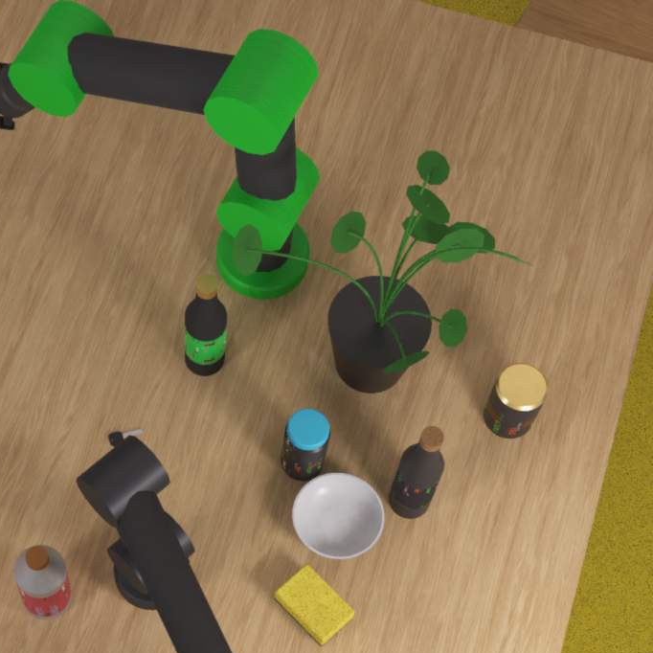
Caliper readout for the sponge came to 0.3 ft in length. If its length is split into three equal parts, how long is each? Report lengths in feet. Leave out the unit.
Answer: 0.1
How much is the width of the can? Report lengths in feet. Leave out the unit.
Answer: 0.2
